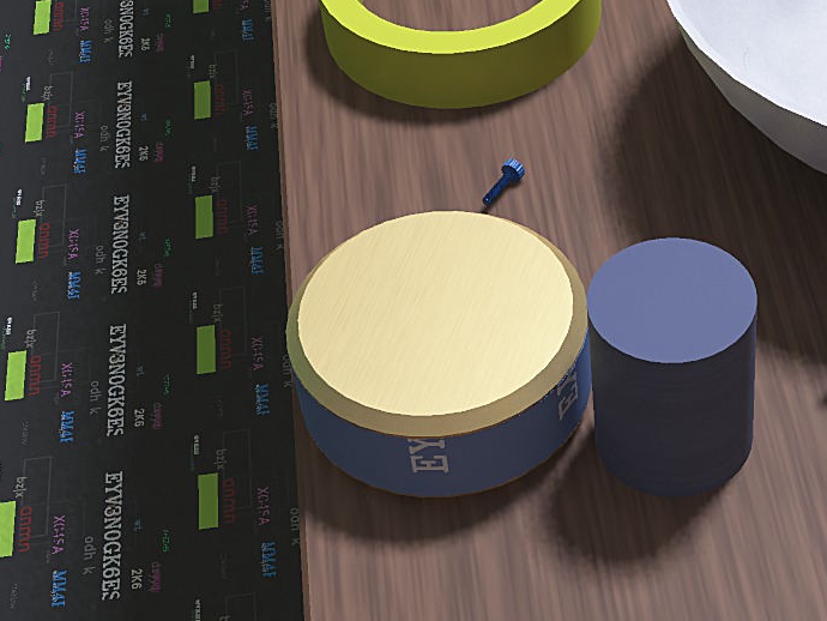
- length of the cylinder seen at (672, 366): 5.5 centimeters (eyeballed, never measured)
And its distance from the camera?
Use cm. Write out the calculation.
Real size ≈ 7.1 cm
Endpoints: (672, 239), (672, 496)
Apparent size = 496 - 239 = 257 px
Focal length ≈ 1940 px
Depth = focal length * real size / apparent size = 1940 * 7.1 / 257 = 53.6 cm
